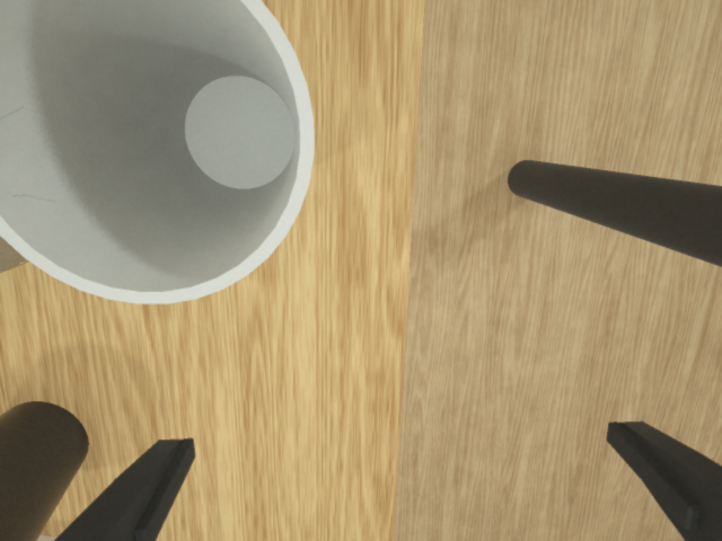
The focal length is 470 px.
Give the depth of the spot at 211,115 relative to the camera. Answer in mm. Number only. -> 201
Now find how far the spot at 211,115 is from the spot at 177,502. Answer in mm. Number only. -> 207
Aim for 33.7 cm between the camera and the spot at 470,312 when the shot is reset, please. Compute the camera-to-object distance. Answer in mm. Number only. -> 1235
